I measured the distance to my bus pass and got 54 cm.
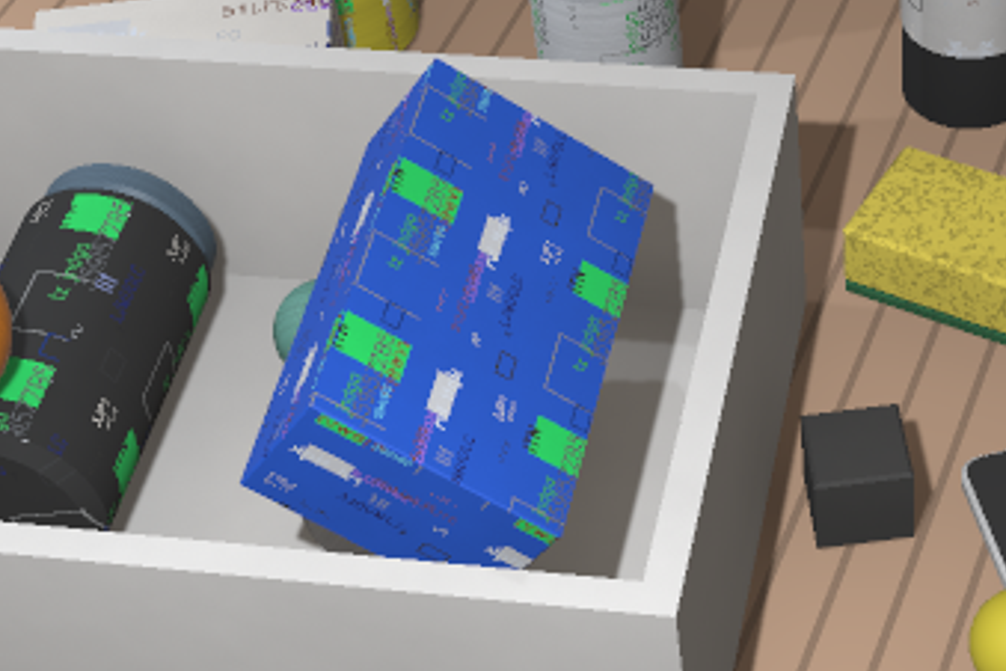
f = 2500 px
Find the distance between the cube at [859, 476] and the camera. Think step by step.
Actual size ~ 3.9 cm
Edge pixels: (805, 482), (911, 469)
Size in the image = sqrt((911 - 805)**2 + (482 - 469)**2) = 107 px
Depth = focal length * actual size / size in the image = 2500 * 3.9 / 107 = 91.1 cm
